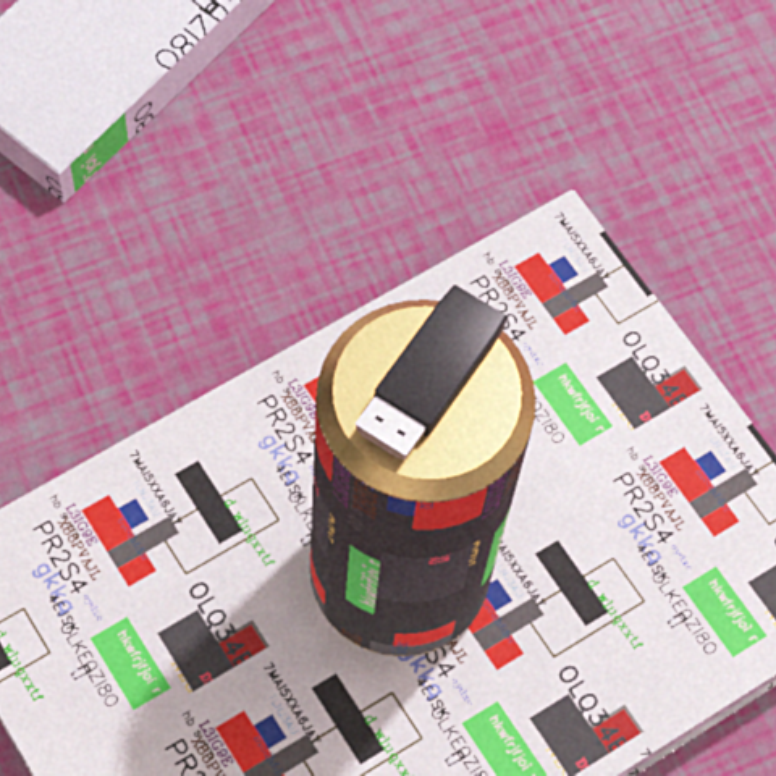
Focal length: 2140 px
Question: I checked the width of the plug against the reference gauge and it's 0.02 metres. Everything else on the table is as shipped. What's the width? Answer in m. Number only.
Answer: 0.02

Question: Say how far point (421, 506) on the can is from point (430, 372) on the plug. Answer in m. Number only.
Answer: 0.038

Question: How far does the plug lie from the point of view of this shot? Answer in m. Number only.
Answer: 0.596

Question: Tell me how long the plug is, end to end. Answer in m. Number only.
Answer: 0.052

